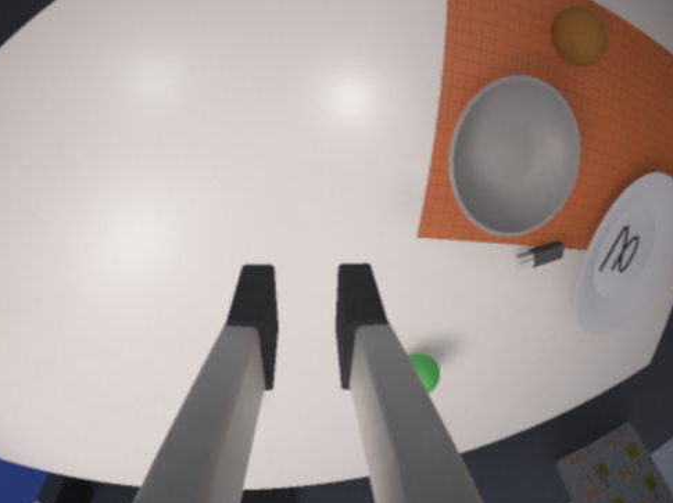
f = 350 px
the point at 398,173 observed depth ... 22.6 centimeters
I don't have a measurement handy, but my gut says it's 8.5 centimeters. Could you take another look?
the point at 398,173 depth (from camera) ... 22.6 centimeters
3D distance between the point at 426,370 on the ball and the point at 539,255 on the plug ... 13.2 centimeters
